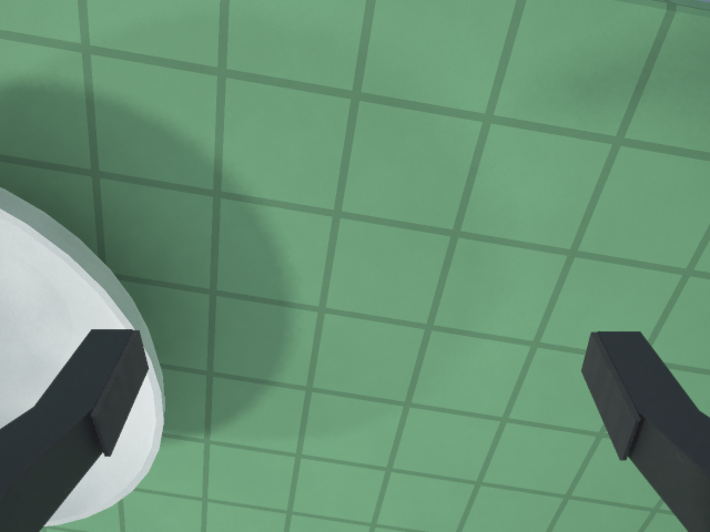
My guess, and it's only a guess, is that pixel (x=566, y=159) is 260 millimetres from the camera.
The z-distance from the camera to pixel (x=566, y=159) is 217 millimetres.
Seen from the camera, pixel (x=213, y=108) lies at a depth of 214 millimetres.
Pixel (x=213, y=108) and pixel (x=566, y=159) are 125 millimetres apart.
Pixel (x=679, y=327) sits 252 millimetres from the camera.
